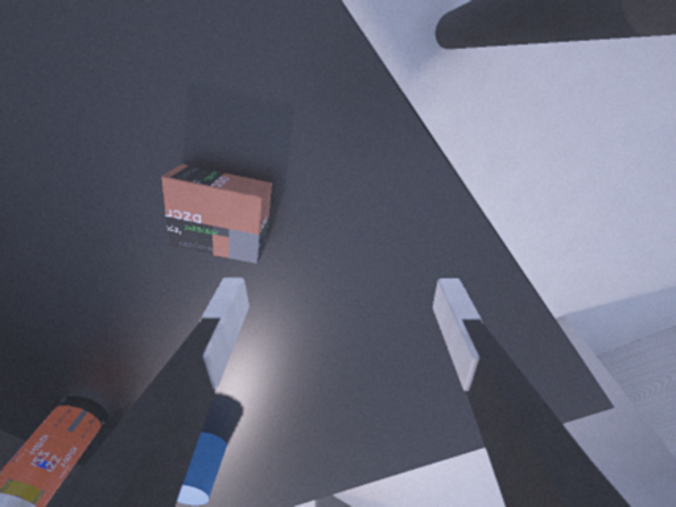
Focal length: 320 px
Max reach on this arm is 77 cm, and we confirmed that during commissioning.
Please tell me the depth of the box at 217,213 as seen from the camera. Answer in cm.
23.9 cm.
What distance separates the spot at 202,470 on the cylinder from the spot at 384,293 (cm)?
36.3 cm.
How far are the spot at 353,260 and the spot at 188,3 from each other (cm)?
21.6 cm.
